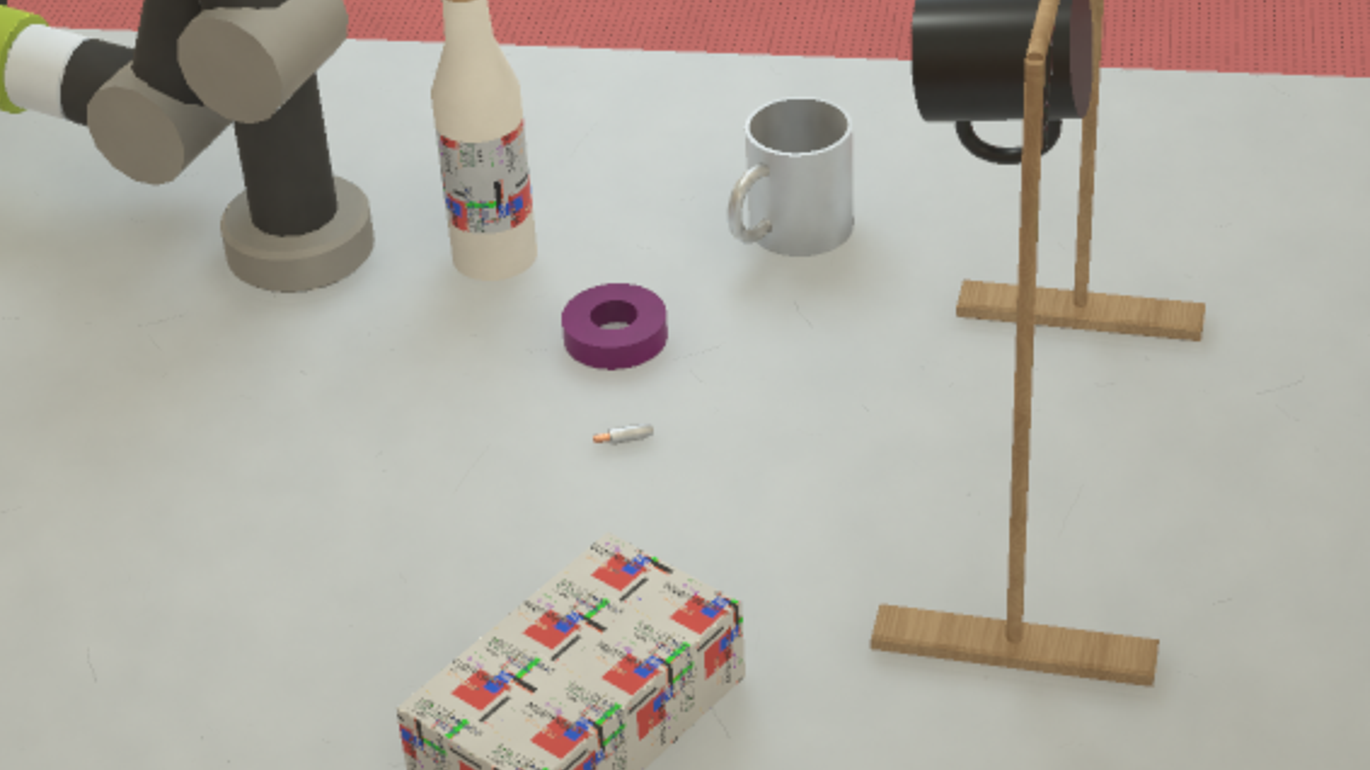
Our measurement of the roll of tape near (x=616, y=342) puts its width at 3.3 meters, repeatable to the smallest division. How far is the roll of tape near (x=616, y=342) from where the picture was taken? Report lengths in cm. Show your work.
3.3 meters can't be right, so I'll go by the picture.
True size: about 6.9 cm
Edges: (562, 326), (666, 326)
Size in the image = 666 - 562 = 104 px
Focal length: about 2620 px
Depth = focal length * true size / size in the image = 2620 * 6.9 / 104 = 173.8 cm
